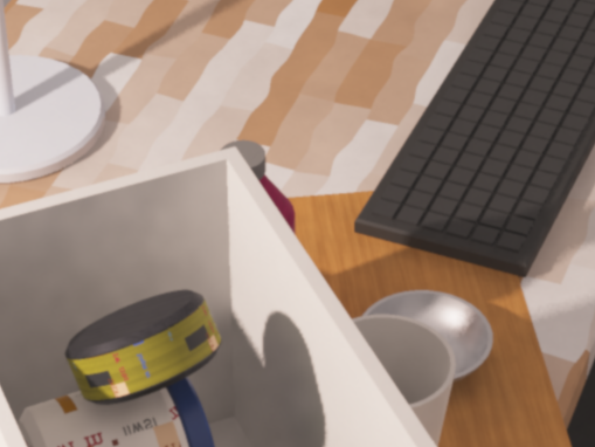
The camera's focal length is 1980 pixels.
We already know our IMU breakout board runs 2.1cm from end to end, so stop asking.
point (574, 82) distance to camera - 158.3cm
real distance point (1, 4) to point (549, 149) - 42.9cm
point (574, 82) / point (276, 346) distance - 49.4cm
